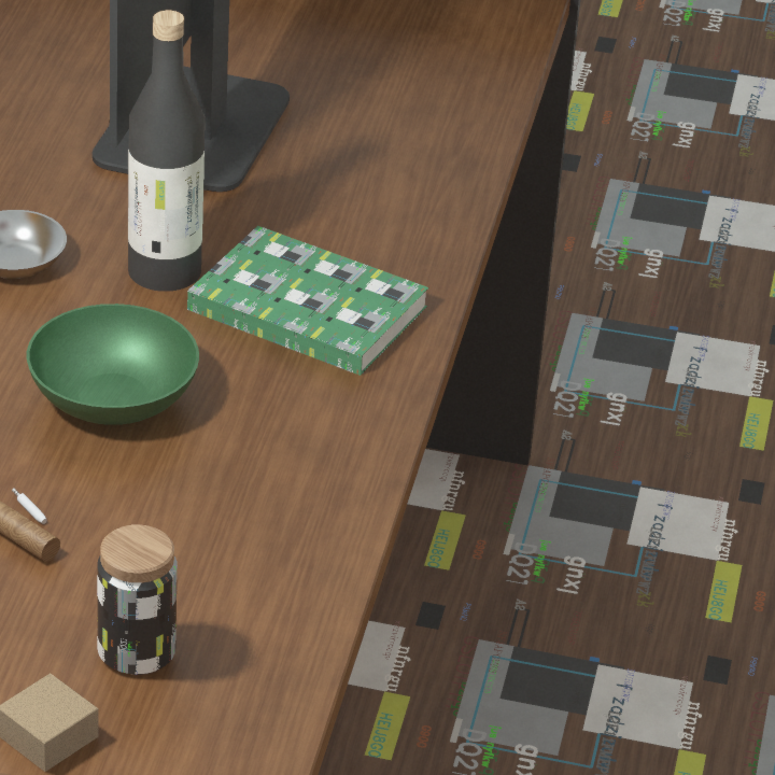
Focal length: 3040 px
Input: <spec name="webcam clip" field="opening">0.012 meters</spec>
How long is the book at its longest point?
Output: 0.21 meters
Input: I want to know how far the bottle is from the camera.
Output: 3.03 meters
